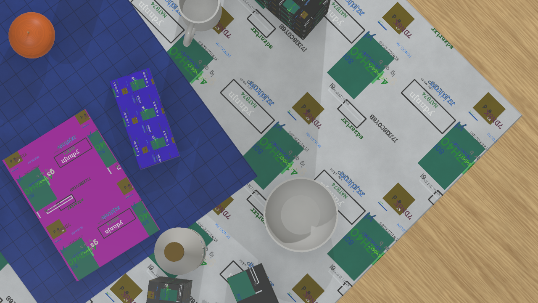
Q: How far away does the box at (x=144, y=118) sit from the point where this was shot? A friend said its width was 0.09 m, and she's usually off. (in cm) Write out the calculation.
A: Actual size: about 7.1 cm
Edges: (125, 125), (164, 112)
Size in the image = sqrt((164 - 125)^2 + (125 - 112)^2) = 41 px
Focal length: about 1710 px
Distance from the camera = focal length * actual size / size in the image = 1710 * 7.1 / 41 = 296.1 cm
